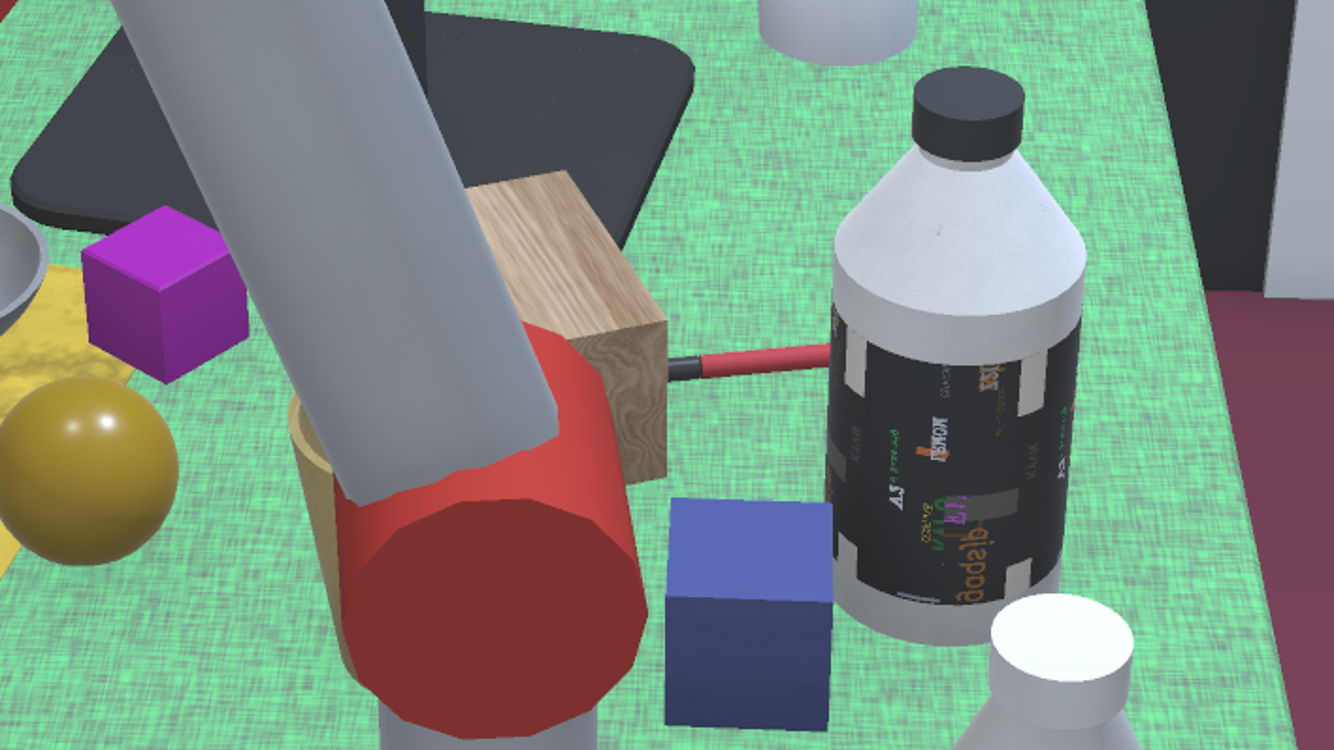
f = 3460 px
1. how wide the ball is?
5.5 centimeters
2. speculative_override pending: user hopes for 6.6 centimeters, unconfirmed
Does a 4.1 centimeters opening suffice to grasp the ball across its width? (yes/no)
No.
